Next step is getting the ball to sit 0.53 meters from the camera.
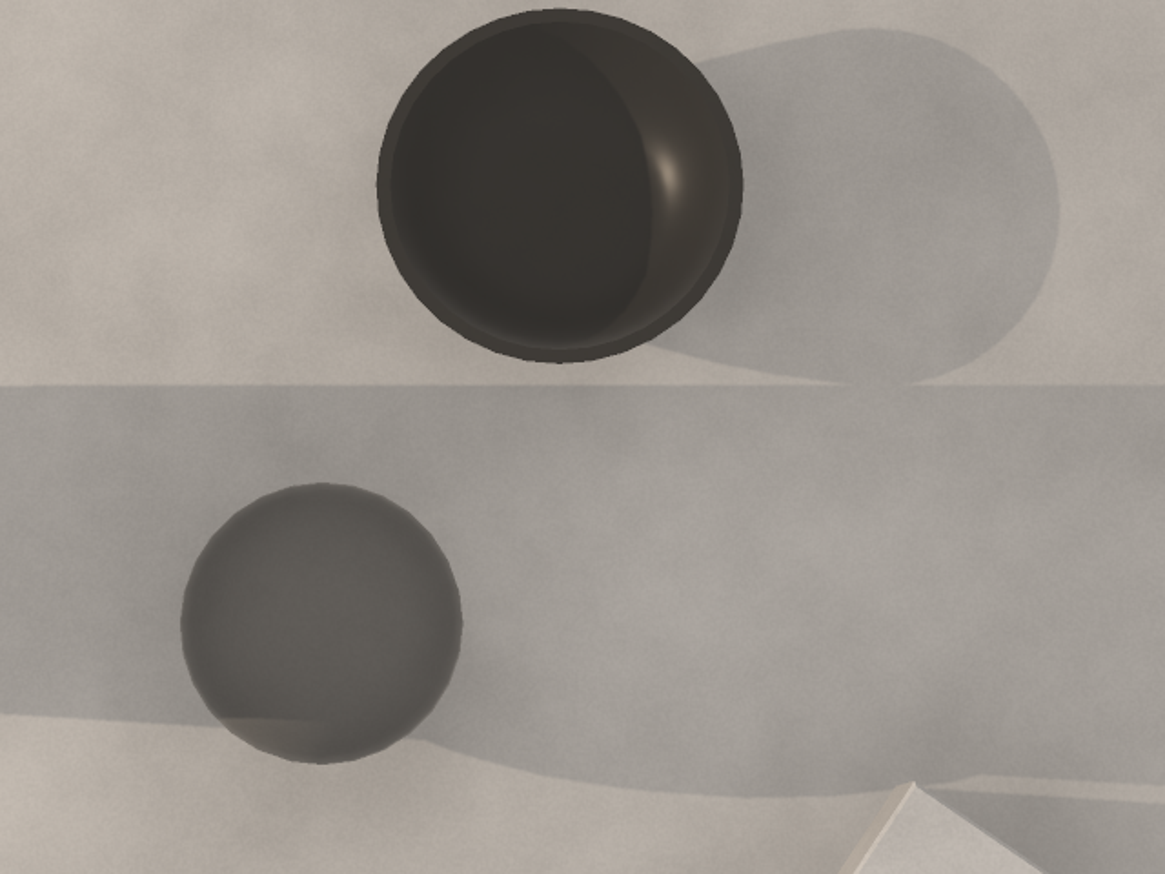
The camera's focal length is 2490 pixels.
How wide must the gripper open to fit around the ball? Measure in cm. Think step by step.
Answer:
Depth ≈ 49.2 cm
Edge pixels: (222, 723), (420, 525)
Apparent size = √((420 − 222)² + (723 − 525)²) = 280 px
True size = depth × apparent size ÷ focal length = 49.2 × 280 ÷ 2490 = 5.5 cm
